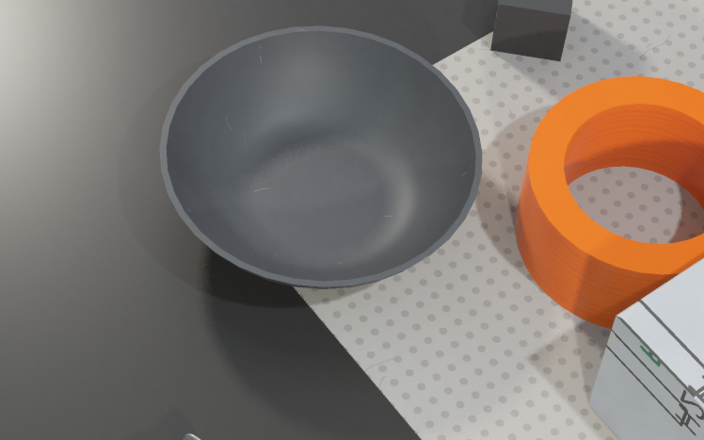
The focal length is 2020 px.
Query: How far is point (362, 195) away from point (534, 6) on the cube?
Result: 125 mm.
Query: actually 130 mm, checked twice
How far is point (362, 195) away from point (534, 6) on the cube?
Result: 130 mm.
